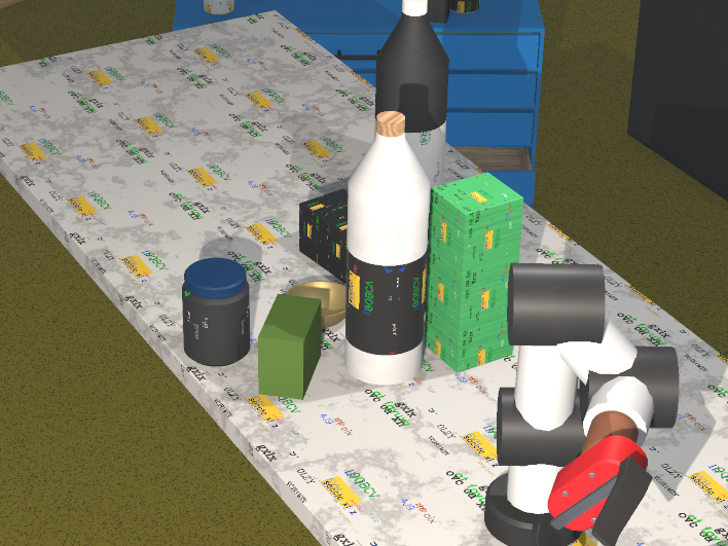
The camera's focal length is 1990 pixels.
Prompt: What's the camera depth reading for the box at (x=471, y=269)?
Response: 2.18 m

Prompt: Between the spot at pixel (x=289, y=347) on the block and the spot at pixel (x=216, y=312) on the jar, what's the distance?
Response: 0.1 m

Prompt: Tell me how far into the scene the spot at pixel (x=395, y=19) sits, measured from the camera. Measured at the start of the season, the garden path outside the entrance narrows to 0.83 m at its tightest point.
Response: 4.29 m

